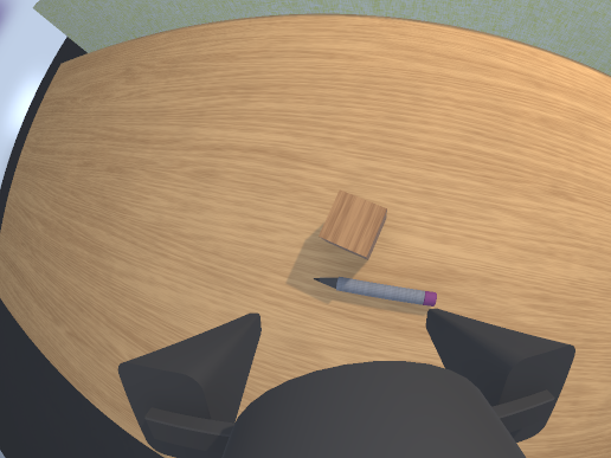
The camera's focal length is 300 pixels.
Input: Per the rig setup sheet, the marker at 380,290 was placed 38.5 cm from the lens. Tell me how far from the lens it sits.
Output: 38.5 cm.
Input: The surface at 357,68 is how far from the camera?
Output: 47 cm.
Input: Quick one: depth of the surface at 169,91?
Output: 57.5 cm.
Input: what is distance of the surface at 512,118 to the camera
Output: 38.8 cm.
